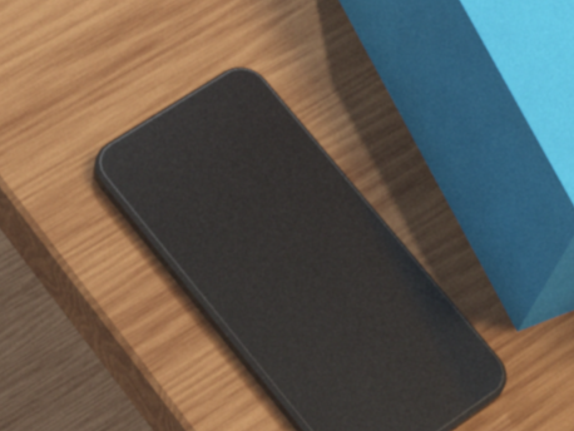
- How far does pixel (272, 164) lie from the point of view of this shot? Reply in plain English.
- I'd estimate 99.2 centimeters.
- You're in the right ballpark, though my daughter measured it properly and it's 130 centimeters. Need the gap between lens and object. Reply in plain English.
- According to the information above, 130 centimeters.
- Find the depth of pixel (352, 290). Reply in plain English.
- 127.9 centimeters from the camera.
